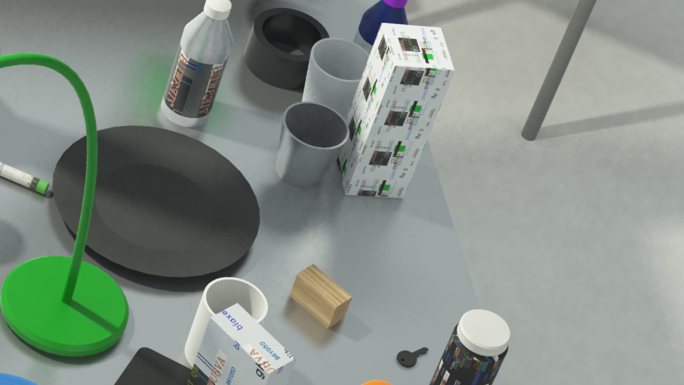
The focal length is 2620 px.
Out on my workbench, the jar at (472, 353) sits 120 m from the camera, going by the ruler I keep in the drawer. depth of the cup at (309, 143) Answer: Approximately 3.13 m.
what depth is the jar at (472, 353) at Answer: It looks closer to 2.79 m, so I'd double-check that 120 m.
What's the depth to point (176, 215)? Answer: The camera is 3.01 m from point (176, 215).
